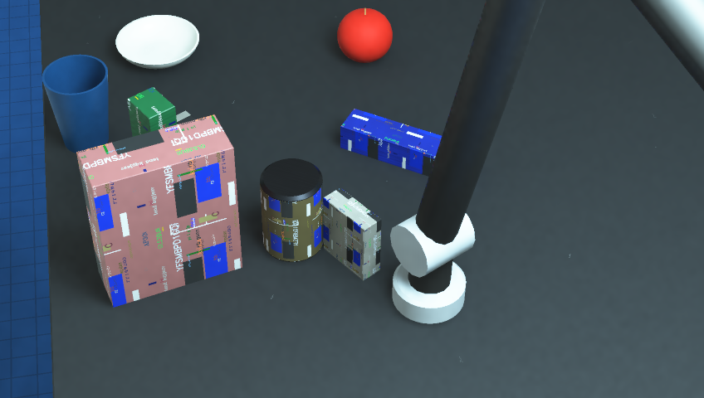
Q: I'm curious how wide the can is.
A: Around 0.07m, I'd say.
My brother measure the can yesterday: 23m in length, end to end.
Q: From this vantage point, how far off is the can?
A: It's 1.51m away.
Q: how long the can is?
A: That 23m doesn't fit this picture. I'd estimate 0.13m.
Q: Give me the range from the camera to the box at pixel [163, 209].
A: Close to 1.45m.
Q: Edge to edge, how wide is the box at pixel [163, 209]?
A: I'd estimate 0.17m.
